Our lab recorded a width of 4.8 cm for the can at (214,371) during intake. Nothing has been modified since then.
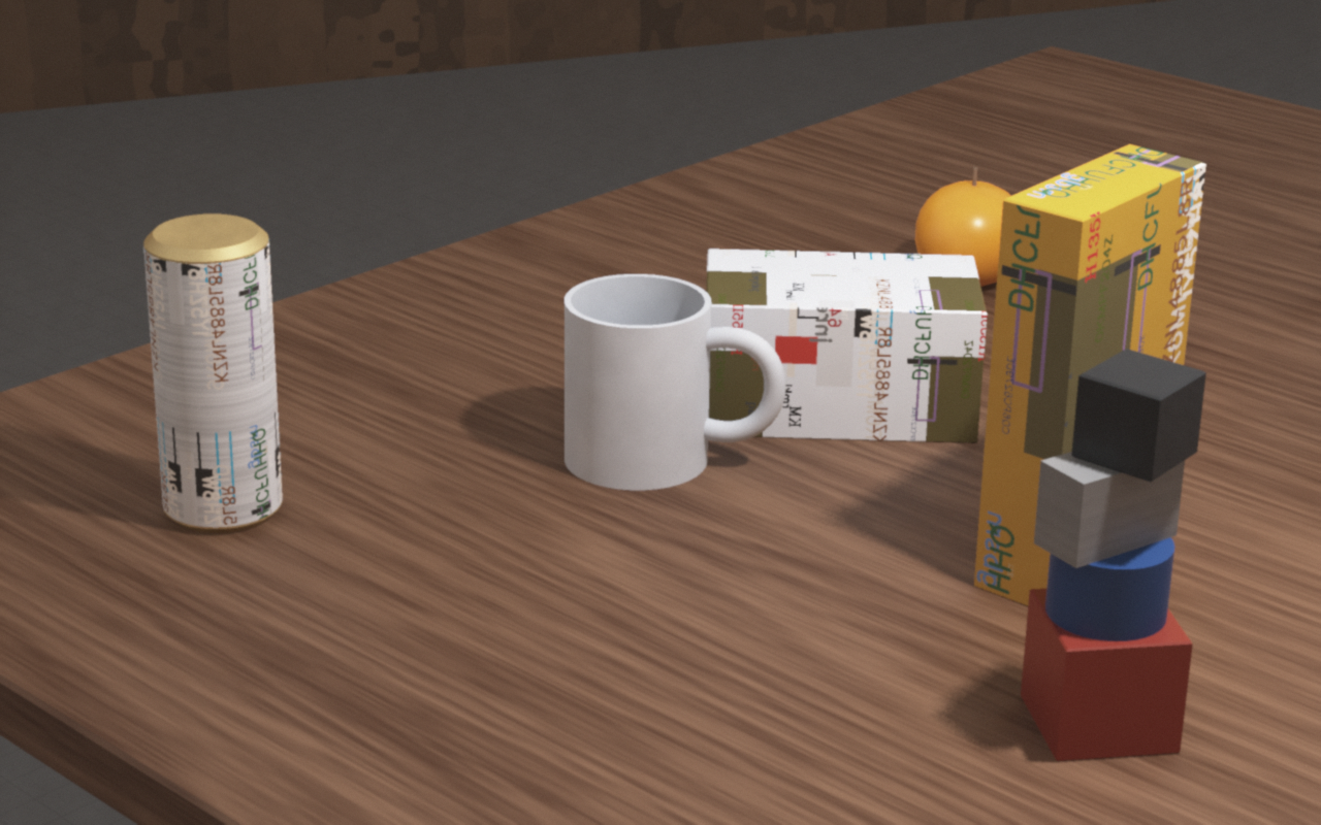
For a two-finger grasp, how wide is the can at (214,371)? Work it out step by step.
Physical size = 4.8 cm (as stated)
There's nothing to calculate: the width is 4.8 cm.
